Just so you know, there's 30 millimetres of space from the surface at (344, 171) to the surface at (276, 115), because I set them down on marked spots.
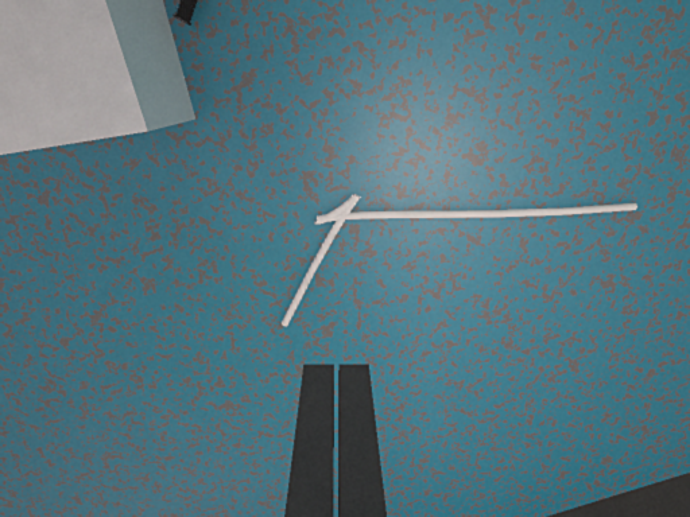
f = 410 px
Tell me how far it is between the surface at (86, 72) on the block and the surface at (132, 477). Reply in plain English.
It comes to 191 millimetres.

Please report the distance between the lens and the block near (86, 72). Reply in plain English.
97 millimetres from the camera.

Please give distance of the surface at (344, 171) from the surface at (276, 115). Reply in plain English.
Using the given value, 30 millimetres.

